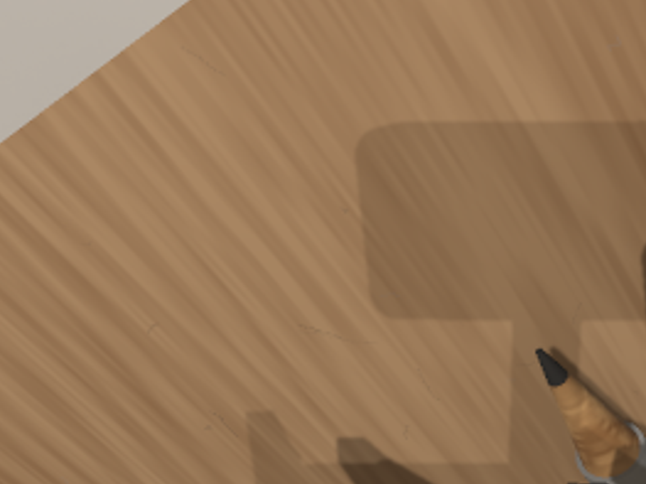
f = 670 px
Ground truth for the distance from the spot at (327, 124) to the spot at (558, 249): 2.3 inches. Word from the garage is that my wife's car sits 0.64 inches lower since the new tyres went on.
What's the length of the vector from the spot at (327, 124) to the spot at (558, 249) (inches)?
2.3 inches

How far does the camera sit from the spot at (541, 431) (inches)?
6.8 inches

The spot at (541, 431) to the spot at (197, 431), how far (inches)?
3.6 inches

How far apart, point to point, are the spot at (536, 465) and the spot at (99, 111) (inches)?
5.6 inches

